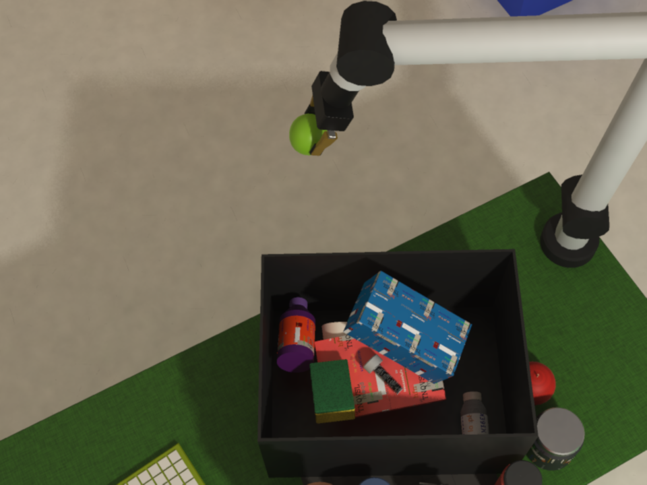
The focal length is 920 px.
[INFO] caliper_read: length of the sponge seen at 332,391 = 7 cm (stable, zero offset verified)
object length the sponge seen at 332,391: 7 cm
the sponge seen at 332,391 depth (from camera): 101 cm
